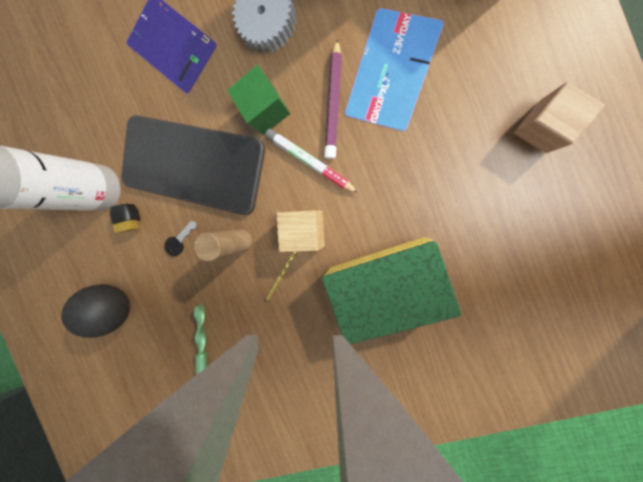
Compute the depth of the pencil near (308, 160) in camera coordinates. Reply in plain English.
Maybe 8.9in.
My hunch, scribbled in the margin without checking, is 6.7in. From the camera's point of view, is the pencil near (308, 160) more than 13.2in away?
nope
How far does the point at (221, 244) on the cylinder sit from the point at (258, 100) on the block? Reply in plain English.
Straight line: 4.6in.
